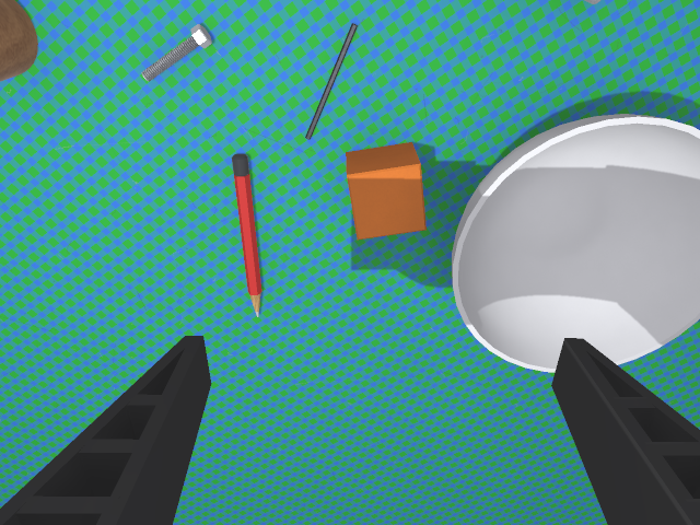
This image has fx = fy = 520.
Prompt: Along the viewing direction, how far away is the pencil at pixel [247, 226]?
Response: 313 millimetres

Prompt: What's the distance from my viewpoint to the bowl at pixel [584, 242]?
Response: 327 millimetres

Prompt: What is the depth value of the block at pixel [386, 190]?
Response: 271 millimetres

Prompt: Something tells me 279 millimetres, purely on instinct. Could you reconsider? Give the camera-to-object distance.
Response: 271 millimetres

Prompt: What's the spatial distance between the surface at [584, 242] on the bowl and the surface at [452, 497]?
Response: 263 millimetres

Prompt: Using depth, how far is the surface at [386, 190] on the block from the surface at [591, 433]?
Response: 174 millimetres

